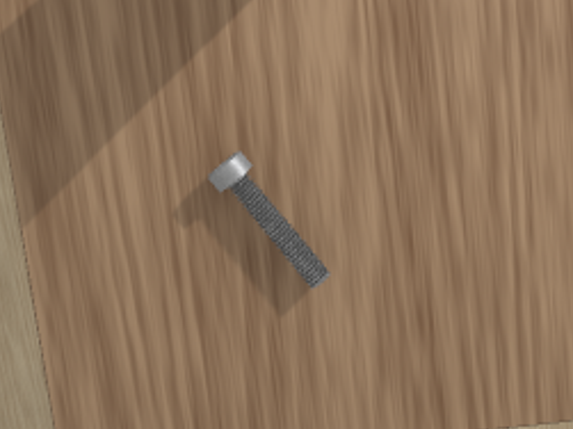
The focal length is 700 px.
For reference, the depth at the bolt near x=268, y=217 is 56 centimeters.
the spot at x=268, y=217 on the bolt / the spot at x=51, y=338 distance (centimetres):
21.8
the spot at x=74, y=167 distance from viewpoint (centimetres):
57.9
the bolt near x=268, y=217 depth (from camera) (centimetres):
56
